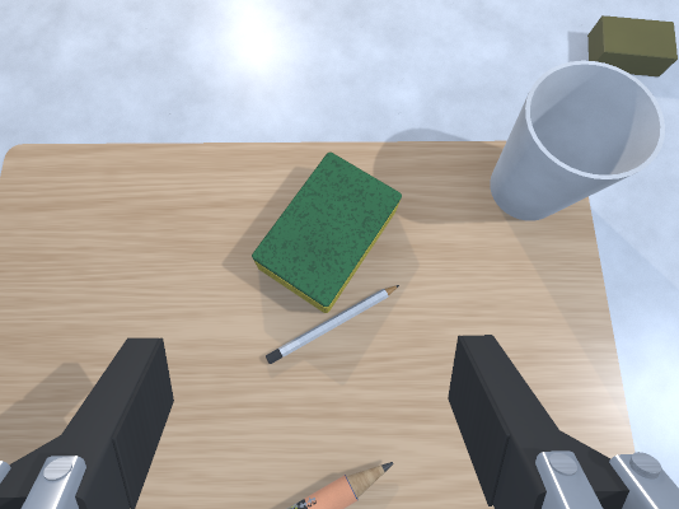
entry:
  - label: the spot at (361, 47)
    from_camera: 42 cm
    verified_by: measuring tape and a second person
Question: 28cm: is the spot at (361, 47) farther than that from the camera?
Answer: yes

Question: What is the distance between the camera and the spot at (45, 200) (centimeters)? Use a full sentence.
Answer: The distance from the camera to the spot at (45, 200) is 36.5cm.

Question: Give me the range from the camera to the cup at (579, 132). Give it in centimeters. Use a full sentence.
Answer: The distance between the lens and the cup at (579, 132) is 34.6cm.

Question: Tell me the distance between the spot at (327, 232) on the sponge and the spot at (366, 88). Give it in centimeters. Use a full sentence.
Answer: The segment joining the spot at (327, 232) on the sponge and the spot at (366, 88) has a length of 15.4cm.

